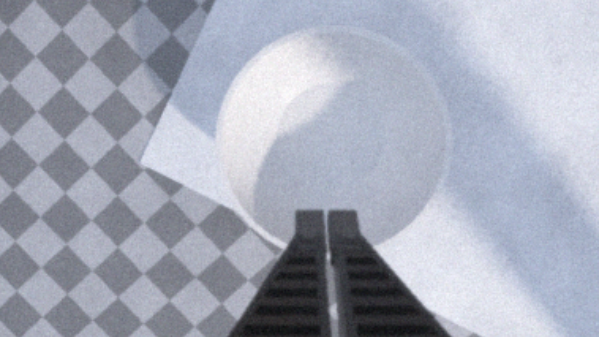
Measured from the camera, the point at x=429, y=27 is 24.3 cm away.
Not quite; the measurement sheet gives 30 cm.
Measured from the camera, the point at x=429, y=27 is 30 cm away.
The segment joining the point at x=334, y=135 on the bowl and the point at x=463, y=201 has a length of 9.9 cm.
